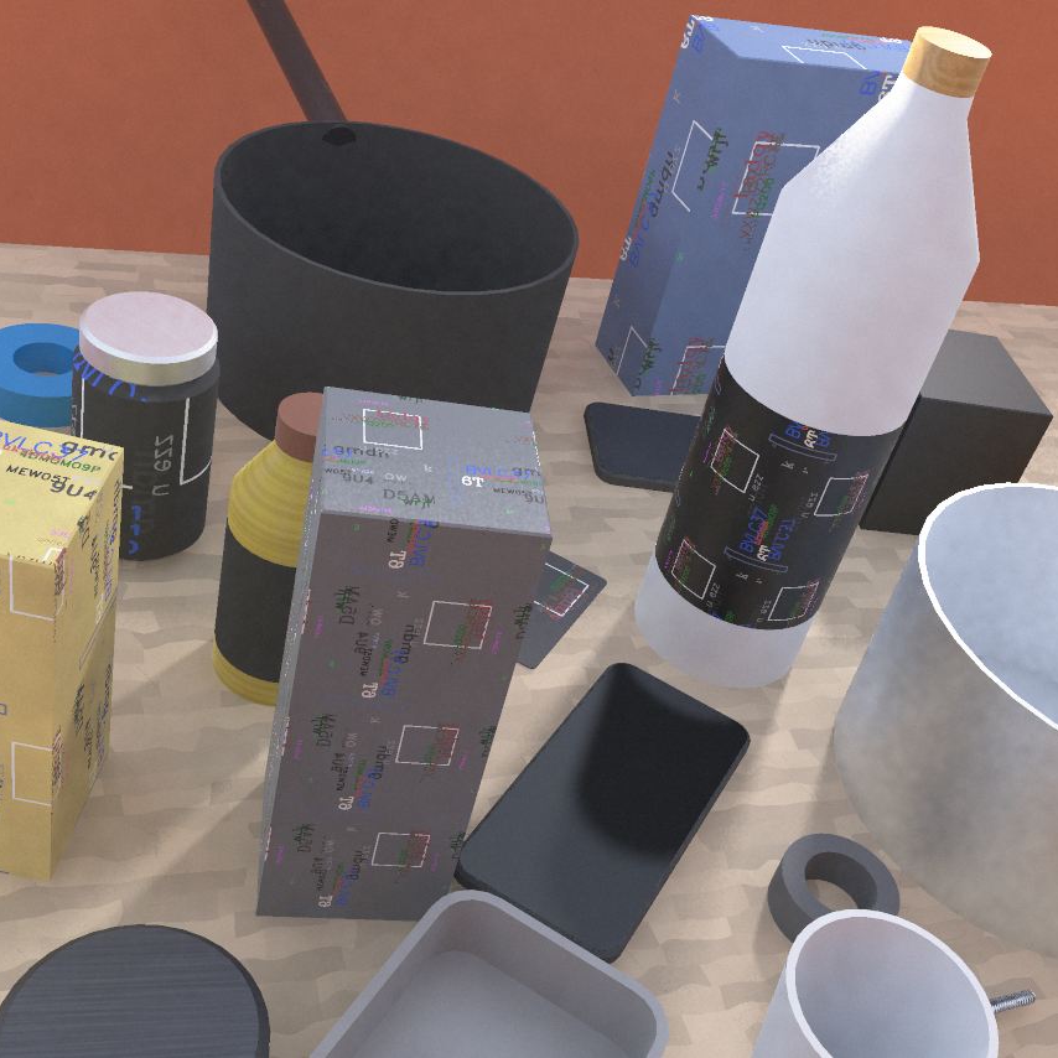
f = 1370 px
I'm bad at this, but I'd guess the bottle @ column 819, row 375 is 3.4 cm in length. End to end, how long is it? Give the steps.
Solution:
Distance from the camera ≈ 59.9 cm
Edge pixels: (676, 668), (967, 38)
Size in the image = √((967 − 676)² + (668 − 38)²) = 694 px
Real size = distance from the camera × size in the image / focal length = 59.9 × 694 / 1370 = 30.3 cm
